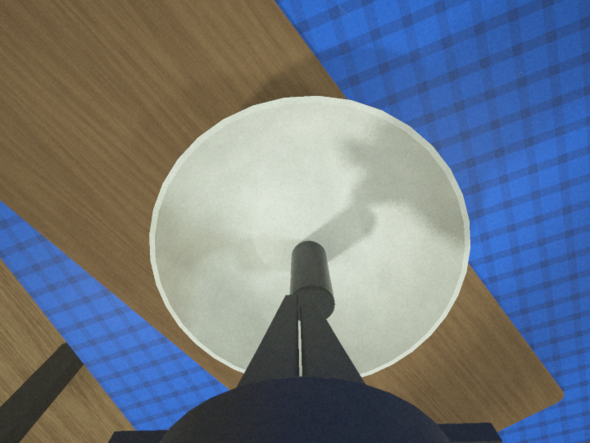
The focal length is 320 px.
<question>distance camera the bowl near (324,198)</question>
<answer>roughly 218mm</answer>
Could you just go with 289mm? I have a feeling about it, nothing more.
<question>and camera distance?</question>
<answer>roughly 218mm</answer>
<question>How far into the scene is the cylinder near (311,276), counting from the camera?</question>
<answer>roughly 182mm</answer>
